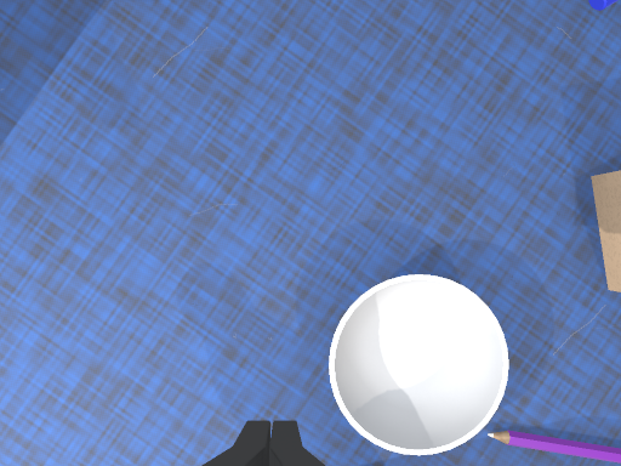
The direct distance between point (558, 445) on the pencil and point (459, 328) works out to 8.9 cm.
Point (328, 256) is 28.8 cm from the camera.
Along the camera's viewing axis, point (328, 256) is 28.8 cm out.
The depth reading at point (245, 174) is 28.7 cm.
